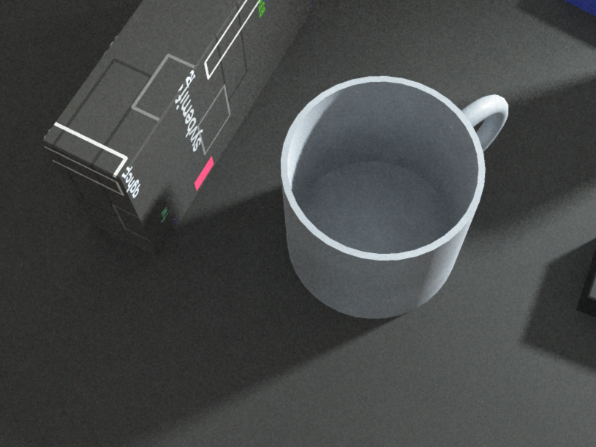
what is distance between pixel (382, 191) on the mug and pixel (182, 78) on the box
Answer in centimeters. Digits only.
13.6
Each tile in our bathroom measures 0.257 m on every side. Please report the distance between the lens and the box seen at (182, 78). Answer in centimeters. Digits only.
41.7
